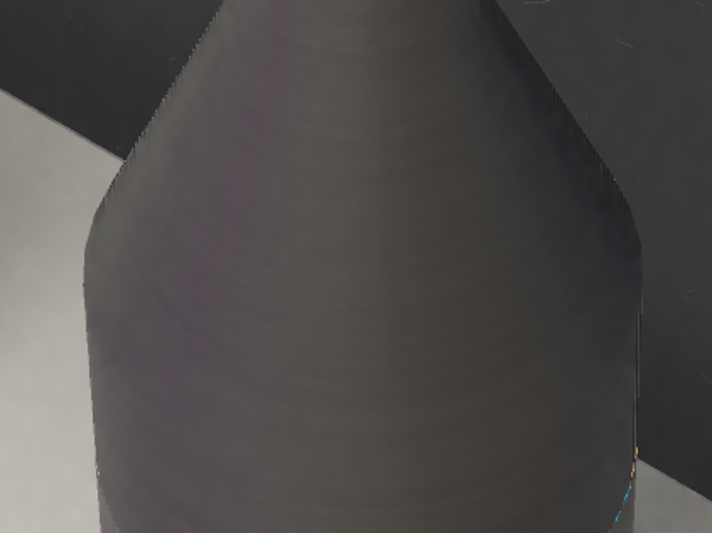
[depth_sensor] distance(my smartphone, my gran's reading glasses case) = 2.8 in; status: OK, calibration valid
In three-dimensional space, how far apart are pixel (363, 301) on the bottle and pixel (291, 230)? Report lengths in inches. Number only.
0.5
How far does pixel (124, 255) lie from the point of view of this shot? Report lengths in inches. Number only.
28.4
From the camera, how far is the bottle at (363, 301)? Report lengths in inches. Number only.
27.5
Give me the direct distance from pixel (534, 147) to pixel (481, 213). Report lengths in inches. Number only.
0.5
